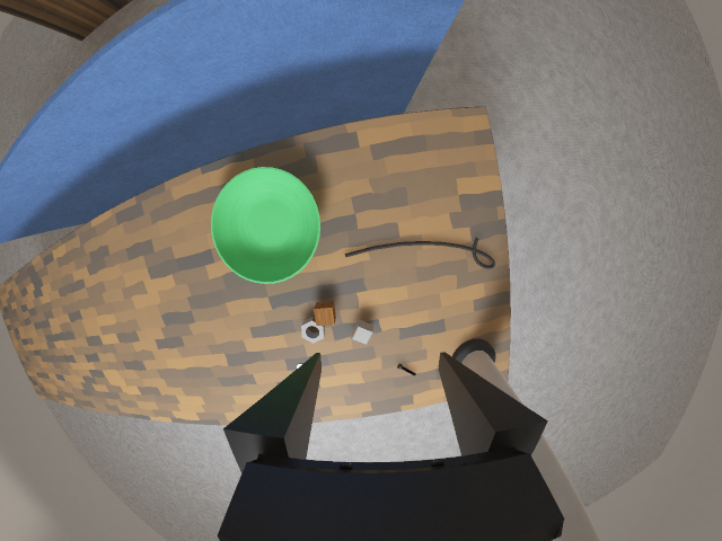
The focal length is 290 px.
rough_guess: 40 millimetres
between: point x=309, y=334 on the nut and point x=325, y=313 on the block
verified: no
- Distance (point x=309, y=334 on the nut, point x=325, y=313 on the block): 63 millimetres
